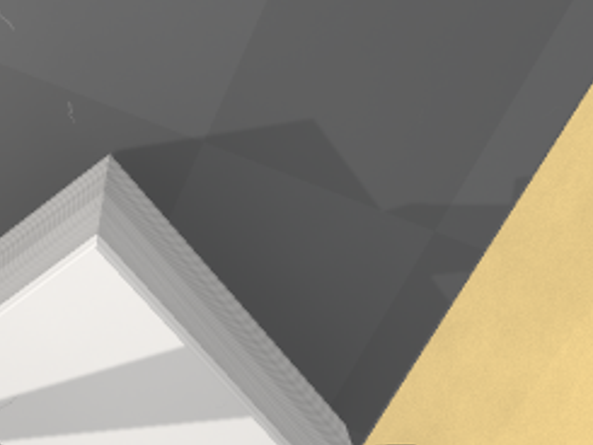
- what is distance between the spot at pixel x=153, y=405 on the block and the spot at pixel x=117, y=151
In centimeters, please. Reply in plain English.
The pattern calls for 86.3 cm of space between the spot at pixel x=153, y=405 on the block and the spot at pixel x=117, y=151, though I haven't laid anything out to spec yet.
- The 3D distance between the spot at pixel x=153, y=405 on the block and the spot at pixel x=117, y=151 comes to 5.1 centimetres.
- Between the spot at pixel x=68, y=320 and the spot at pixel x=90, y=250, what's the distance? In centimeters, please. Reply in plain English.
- A string stretched from the spot at pixel x=68, y=320 to the spot at pixel x=90, y=250 would measure 1.3 centimetres.
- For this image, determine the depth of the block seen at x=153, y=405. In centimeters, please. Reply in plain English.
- The camera is separated from the block seen at x=153, y=405 by 13.5 centimetres.
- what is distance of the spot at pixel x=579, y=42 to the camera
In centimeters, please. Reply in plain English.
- Measured from the camera, the spot at pixel x=579, y=42 is 16.3 centimetres away.
